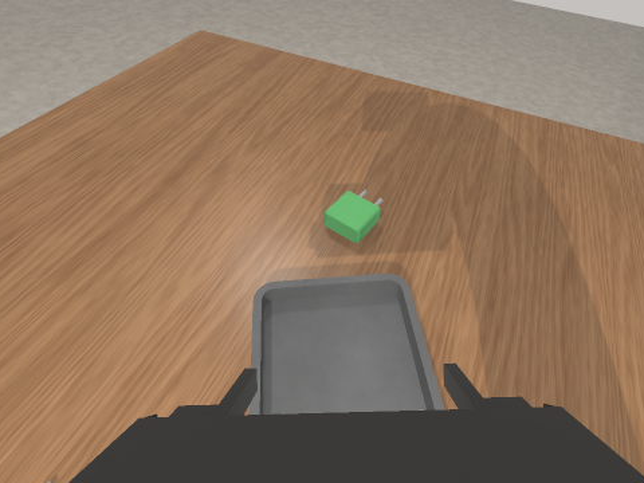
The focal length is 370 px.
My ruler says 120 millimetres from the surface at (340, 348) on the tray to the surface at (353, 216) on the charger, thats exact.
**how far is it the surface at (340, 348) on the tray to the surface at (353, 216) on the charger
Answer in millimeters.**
120 millimetres

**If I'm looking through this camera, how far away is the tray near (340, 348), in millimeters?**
272 millimetres

